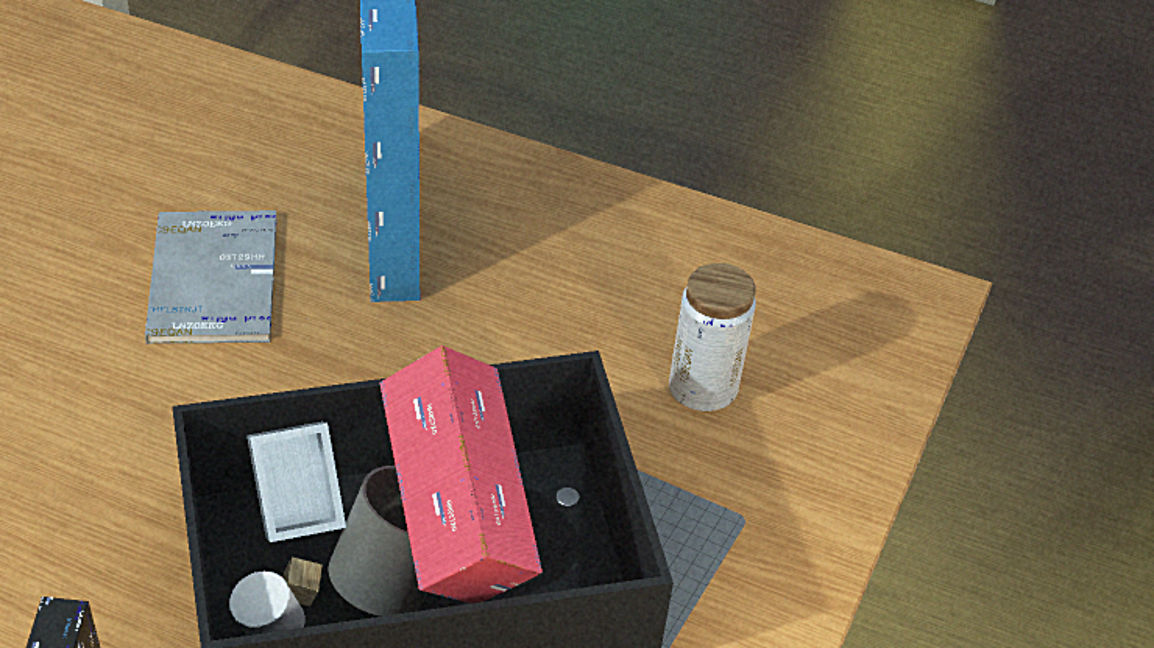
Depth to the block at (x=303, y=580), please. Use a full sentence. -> The z-distance from the camera to the block at (x=303, y=580) is 153 cm.
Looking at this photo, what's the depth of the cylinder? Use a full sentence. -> The cylinder has a depth from the camera of 148 cm.
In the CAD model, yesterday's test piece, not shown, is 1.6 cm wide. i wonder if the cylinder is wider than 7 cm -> no
